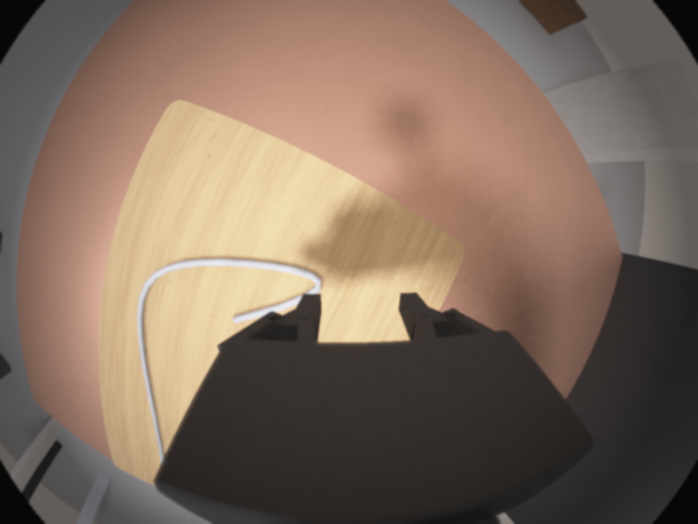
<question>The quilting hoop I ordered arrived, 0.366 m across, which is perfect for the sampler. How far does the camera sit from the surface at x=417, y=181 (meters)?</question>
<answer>roughly 0.188 meters</answer>
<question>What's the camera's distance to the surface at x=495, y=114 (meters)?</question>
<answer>roughly 0.198 meters</answer>
